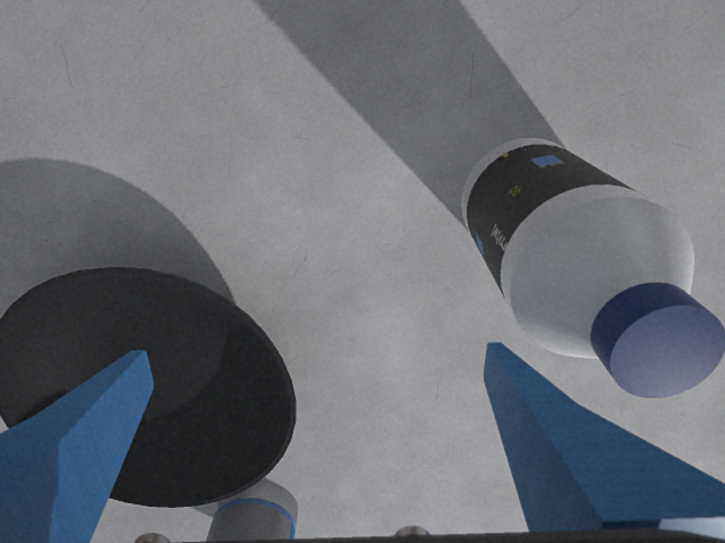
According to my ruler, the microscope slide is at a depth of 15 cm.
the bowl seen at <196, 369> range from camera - 30 cm.
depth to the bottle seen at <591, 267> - 15 cm.
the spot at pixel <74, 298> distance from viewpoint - 26 cm.
